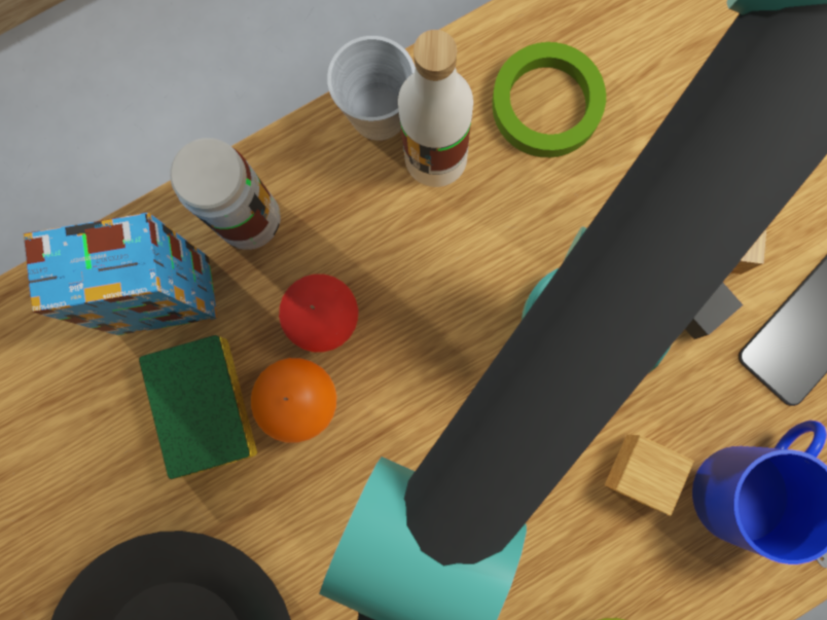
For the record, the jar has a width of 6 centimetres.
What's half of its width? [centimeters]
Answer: 3 cm
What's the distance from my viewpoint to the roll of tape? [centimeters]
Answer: 83.6 cm
